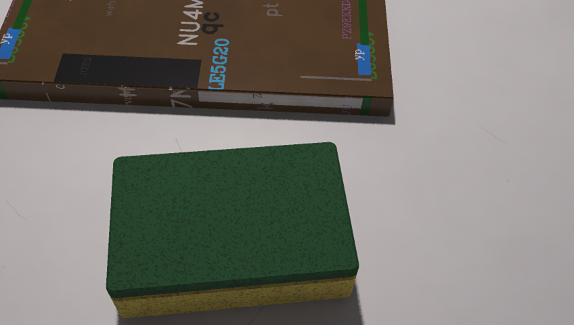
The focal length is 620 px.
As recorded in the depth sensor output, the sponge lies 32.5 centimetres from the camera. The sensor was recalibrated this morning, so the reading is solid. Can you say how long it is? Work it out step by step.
Distance ≈ 32.5 cm (as stated)
Edge pixels: (109, 238), (349, 216)
Size in the image = sqrt((349 - 109)^2 + (238 - 216)^2) = 241 px
Actual size = distance * size in the image / focal length = 32.5 * 241 / 620 = 12.6 cm
